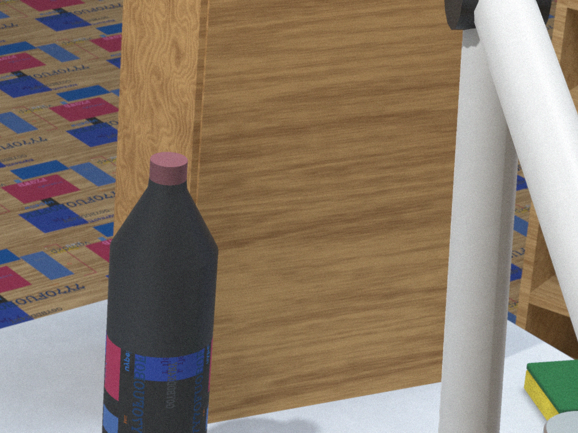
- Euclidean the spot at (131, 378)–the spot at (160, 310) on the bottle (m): 0.07
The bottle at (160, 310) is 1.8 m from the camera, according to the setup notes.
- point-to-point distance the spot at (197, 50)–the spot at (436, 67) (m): 0.23
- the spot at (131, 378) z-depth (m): 1.83
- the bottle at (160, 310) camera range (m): 1.8
